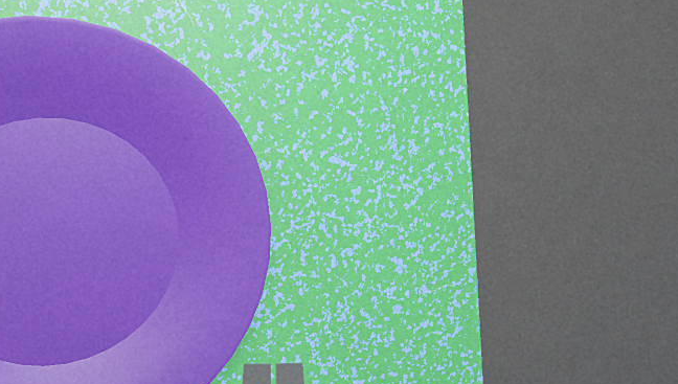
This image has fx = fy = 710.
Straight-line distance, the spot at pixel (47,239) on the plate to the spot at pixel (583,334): 133 cm.
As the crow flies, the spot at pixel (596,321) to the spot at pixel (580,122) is 43 cm.
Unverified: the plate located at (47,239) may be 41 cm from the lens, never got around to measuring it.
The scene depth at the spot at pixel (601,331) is 152.4 cm.
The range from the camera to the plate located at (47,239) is 39.2 cm.
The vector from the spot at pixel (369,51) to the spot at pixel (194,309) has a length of 19.8 cm.
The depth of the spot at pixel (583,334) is 150.5 cm.
